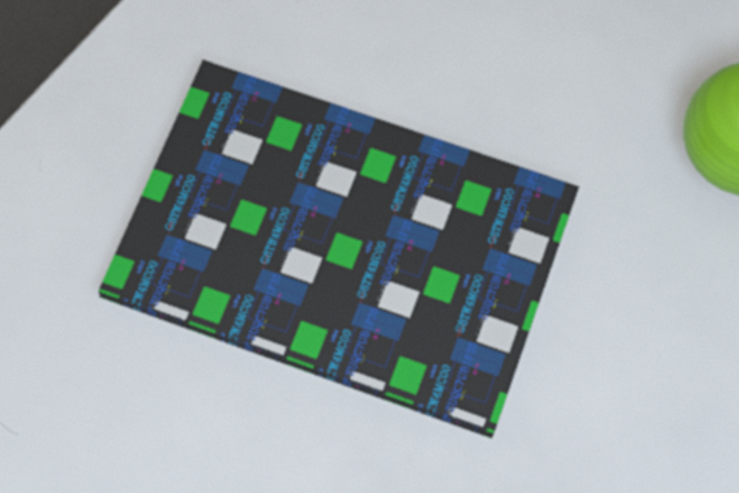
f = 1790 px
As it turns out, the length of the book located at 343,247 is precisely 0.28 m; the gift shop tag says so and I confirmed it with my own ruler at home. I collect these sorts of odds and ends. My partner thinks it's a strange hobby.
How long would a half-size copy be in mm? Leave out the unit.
140
